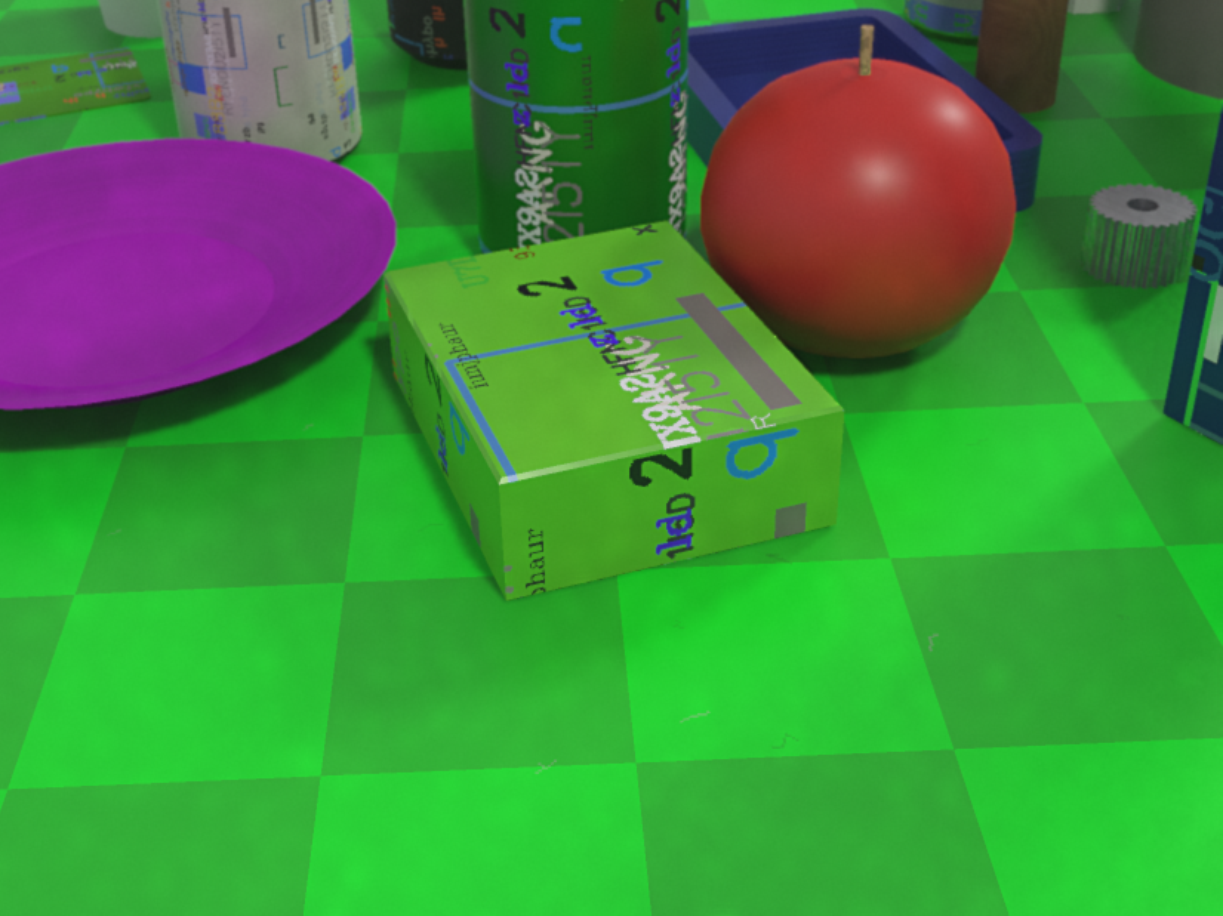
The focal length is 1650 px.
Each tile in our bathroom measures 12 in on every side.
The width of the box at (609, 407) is 3.1 in.
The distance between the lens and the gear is 15.4 in.
